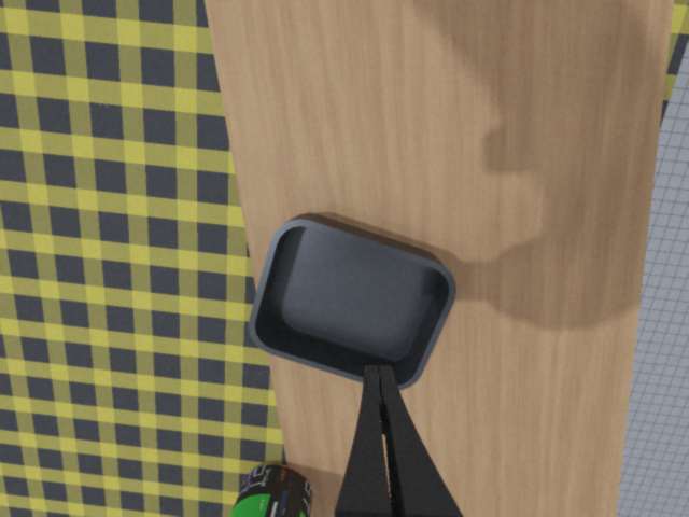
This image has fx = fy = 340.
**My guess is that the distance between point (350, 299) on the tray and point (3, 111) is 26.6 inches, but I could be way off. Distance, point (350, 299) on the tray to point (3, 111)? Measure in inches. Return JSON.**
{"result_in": 11.3}

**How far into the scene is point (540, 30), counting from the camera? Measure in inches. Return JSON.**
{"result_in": 8.5}

